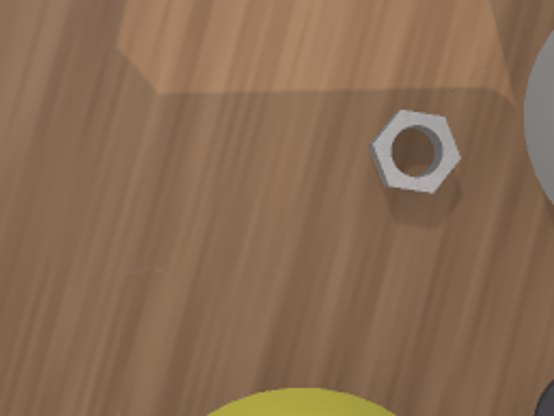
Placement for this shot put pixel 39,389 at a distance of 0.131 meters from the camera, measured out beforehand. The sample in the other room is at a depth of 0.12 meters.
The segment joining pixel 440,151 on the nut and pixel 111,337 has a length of 0.064 meters.
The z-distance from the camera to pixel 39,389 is 0.131 meters.
